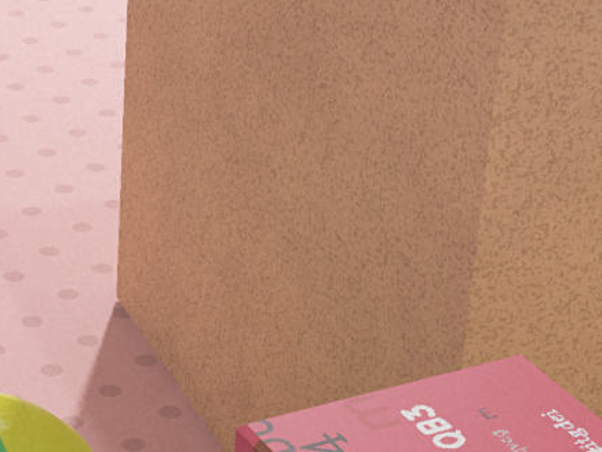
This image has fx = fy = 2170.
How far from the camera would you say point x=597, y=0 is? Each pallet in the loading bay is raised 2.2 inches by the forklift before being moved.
Close to 16.3 inches.
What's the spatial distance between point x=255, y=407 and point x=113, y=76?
It comes to 10.4 inches.
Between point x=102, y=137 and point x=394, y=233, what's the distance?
Roughly 11.7 inches.
